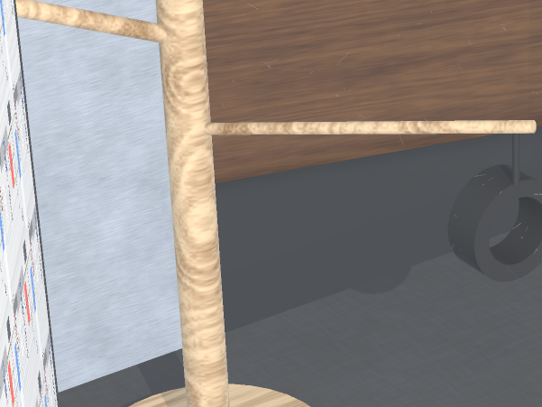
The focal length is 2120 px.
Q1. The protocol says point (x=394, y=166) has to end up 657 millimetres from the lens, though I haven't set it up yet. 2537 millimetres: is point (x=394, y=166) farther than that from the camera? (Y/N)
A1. Y.

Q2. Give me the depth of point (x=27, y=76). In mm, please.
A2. 2335

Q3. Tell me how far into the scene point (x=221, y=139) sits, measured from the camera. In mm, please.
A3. 3352

